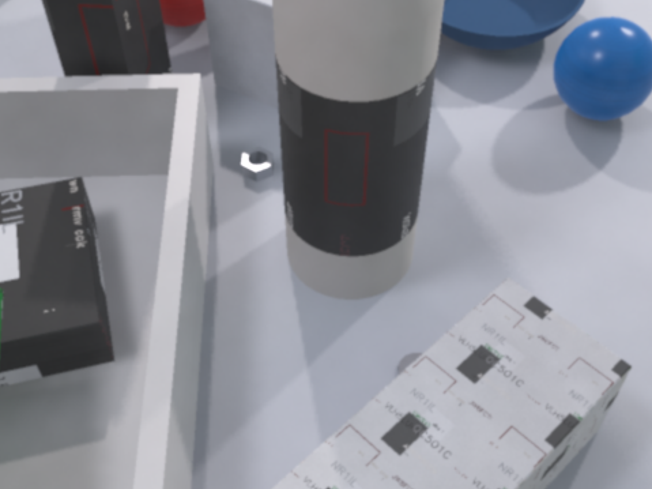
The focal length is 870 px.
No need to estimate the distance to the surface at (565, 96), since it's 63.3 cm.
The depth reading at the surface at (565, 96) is 63.3 cm.
